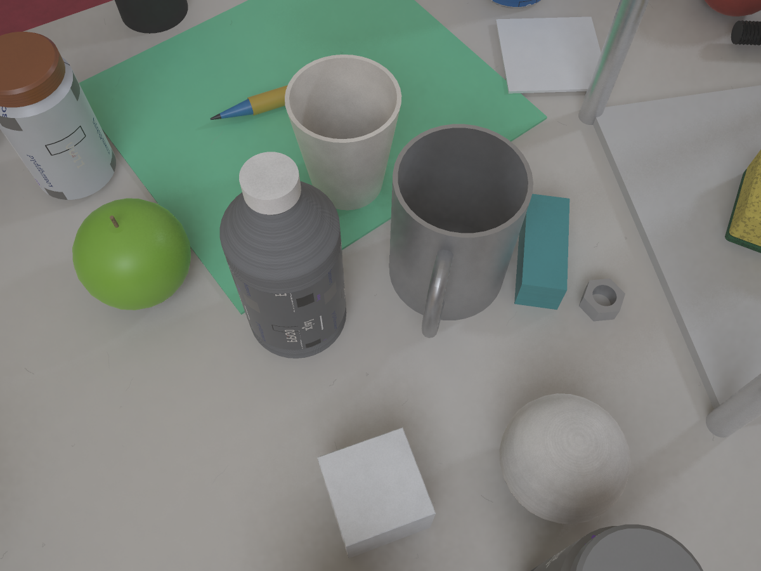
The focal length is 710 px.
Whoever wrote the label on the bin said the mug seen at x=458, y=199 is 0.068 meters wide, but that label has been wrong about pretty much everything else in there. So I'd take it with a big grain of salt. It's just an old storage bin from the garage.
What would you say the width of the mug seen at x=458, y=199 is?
approximately 0.078 meters
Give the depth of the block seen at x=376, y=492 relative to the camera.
approximately 0.396 meters
